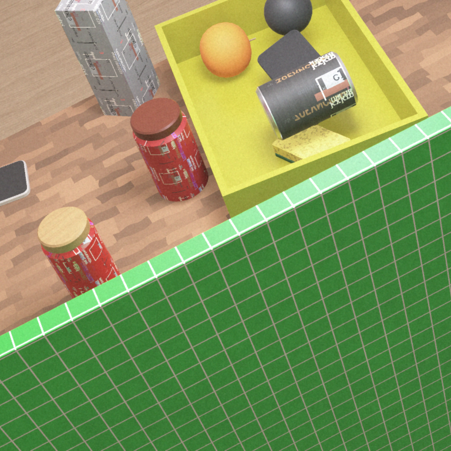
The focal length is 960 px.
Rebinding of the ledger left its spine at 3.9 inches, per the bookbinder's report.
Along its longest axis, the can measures 4.4 inches.
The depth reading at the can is 45.9 inches.
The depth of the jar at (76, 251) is 42.4 inches.
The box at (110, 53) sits 51.4 inches from the camera.
